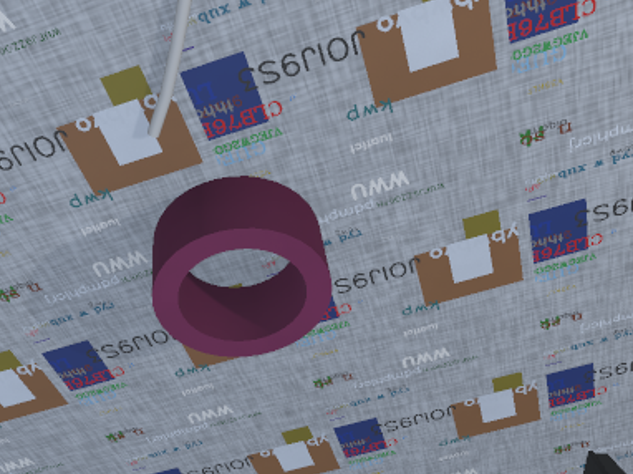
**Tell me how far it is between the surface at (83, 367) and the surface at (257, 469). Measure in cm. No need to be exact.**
19 cm

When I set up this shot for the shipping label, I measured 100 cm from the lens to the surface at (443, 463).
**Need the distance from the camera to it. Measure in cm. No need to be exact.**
100 cm

